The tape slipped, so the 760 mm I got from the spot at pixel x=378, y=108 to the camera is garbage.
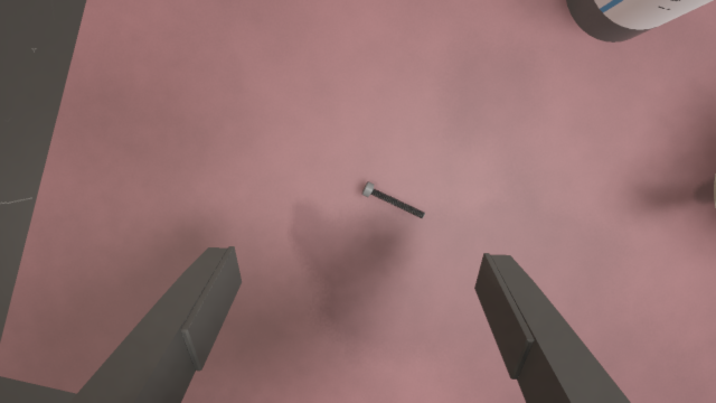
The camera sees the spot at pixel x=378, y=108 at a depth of 166 mm.
